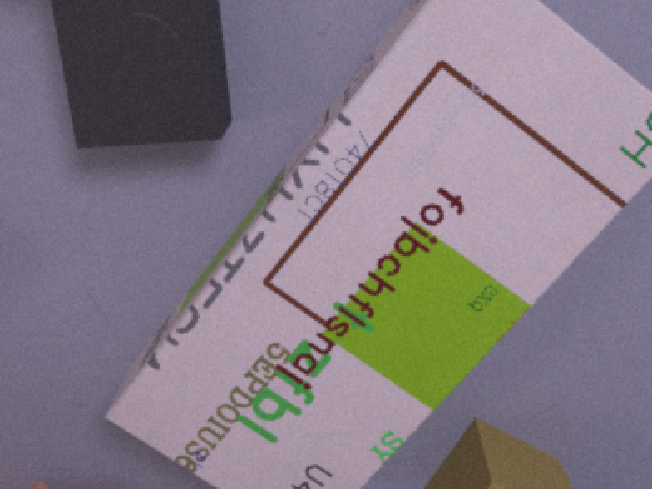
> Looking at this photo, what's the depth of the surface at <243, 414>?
It's roughly 9.7 inches from the lens.
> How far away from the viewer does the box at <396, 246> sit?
Somewhere near 8.8 inches.
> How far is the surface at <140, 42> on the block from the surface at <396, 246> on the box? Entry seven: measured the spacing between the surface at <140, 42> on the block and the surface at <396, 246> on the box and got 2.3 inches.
I'll go with the given 2.3 inches.
